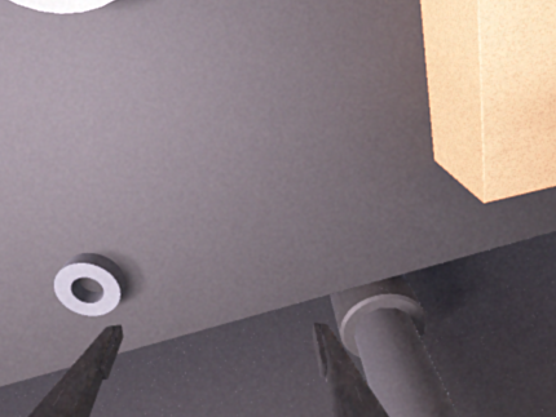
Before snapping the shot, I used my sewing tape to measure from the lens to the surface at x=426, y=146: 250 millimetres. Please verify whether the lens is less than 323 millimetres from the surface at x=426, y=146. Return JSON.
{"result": true}
